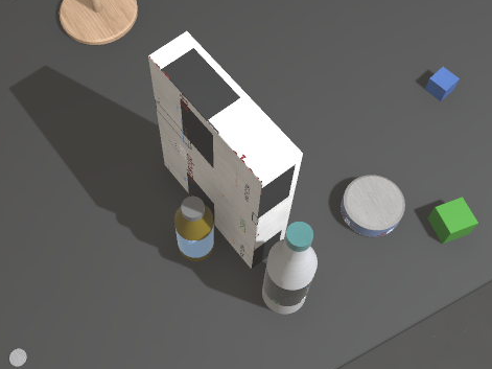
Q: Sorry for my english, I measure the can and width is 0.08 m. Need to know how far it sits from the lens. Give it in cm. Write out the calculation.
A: Physical size = 8.0 cm (your figure)
Endpoints: (345, 192), (399, 219)
Apparent size = sqrt((399 - 345)**2 + (219 - 192)**2) = 60 px
Focal length ~ 730 px
Distance from the camera = focal length * physical size / apparent size = 730 * 8.0 / 60 = 97.3 cm
